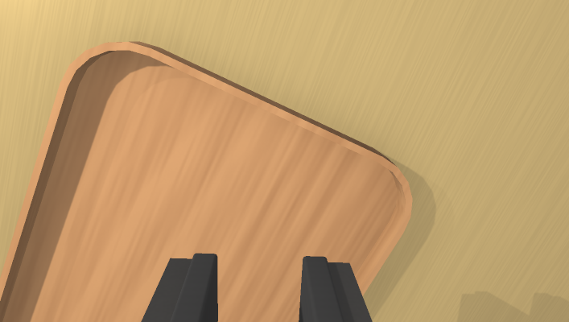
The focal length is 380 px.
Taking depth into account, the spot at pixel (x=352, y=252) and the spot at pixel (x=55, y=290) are 0.16 m apart.
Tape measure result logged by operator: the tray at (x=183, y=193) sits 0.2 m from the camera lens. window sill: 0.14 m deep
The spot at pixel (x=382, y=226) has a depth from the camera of 0.21 m.
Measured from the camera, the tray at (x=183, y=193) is 0.2 m away.
